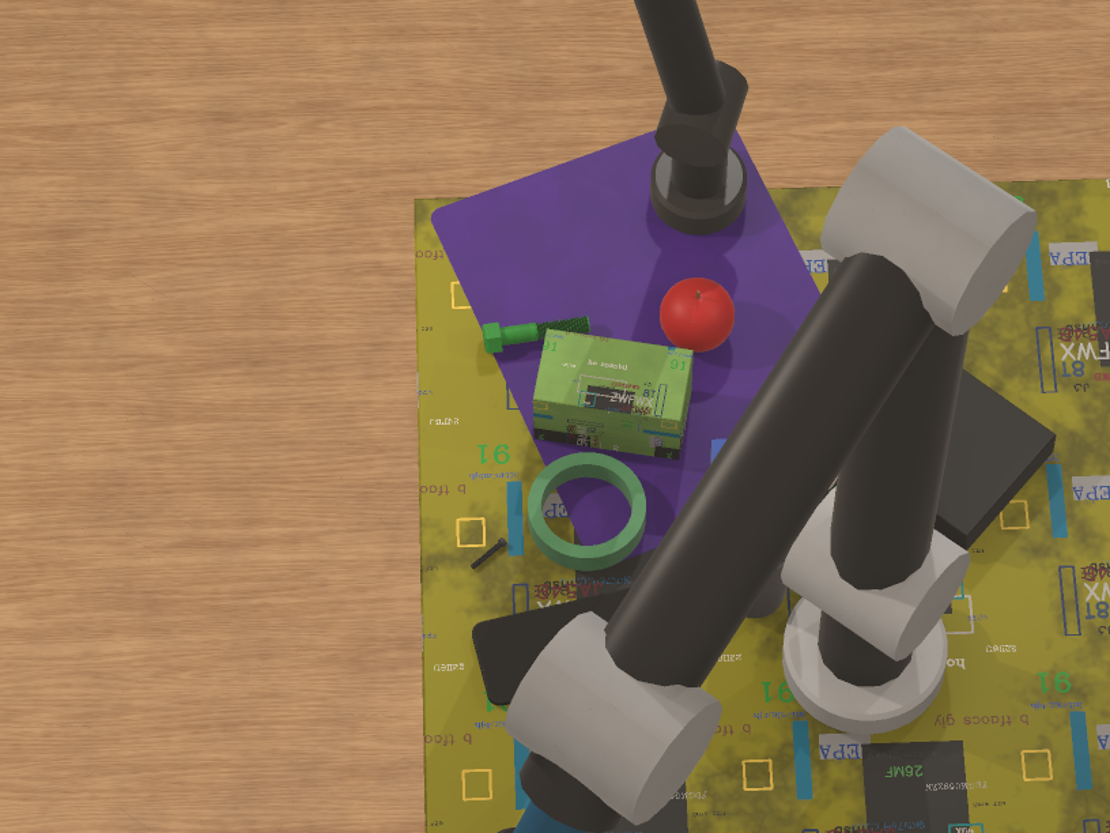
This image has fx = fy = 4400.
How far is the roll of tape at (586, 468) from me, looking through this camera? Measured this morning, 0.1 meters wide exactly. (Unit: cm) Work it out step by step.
Real size = 10.0 cm, as given
Endpoints: (528, 511), (645, 511)
Size in the image = 645 - 528 = 117 px
Distance from the camera = focal length * real size / size in the image = 4400 * 10.0 / 117 = 376.1 cm
